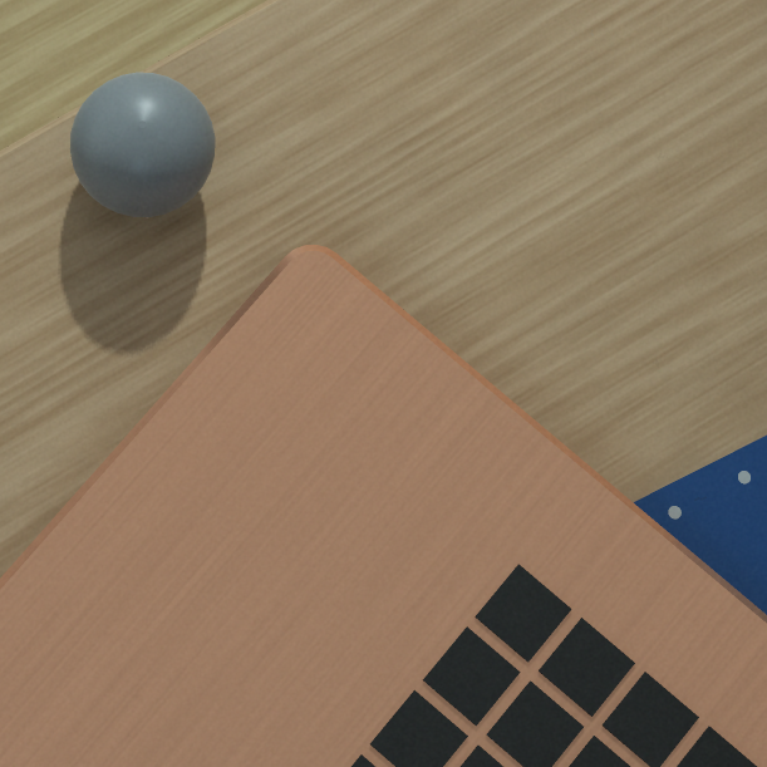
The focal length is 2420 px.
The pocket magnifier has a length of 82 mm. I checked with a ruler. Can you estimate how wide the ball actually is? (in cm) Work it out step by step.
Distance from the camera ≈ 56.8 cm
Opposite edges: (70, 144), (214, 144)
Apparent size = 214 - 70 = 144 px
Physical size = distance from the camera × apparent size / focal length = 56.8 × 144 / 2420 = 3.4 cm
